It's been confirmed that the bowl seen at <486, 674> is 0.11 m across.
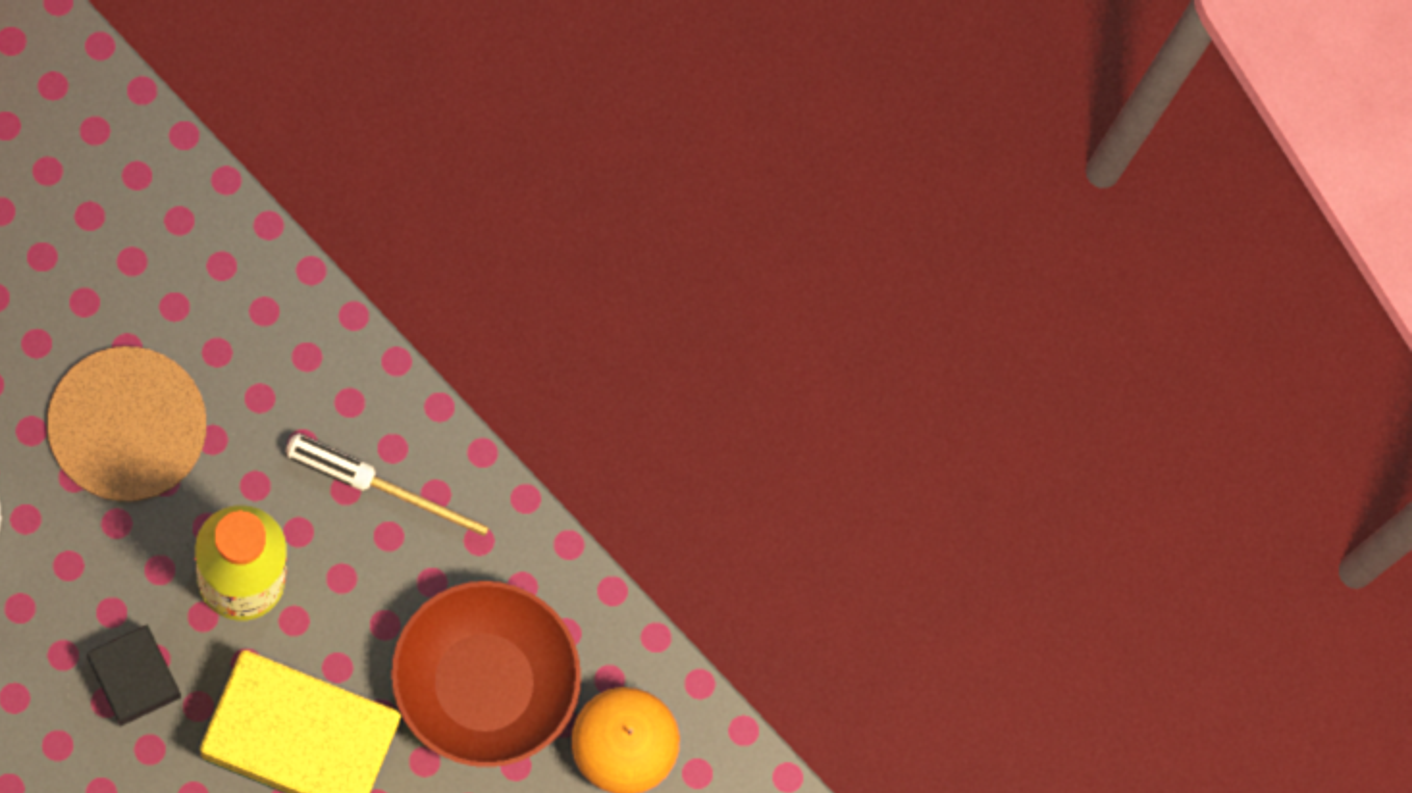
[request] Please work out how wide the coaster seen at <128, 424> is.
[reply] approximately 0.09 m
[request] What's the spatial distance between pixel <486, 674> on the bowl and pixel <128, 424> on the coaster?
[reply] approximately 0.26 m
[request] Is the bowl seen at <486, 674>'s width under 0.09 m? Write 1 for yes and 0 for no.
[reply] 0
